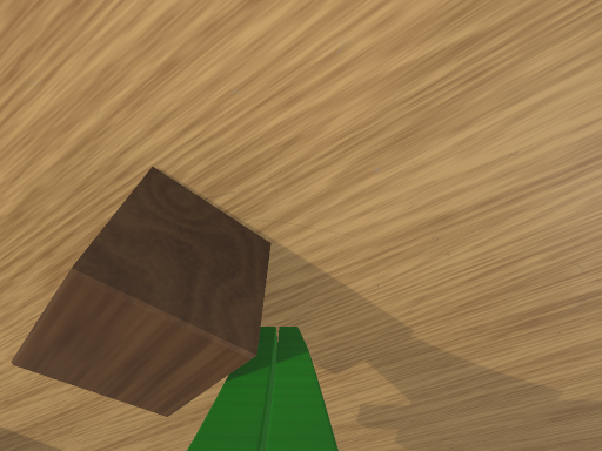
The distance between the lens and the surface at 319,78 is 8.1 cm.
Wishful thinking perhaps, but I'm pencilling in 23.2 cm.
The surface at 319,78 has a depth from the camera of 8.1 cm.
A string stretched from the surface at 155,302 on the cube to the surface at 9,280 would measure 9.7 cm.
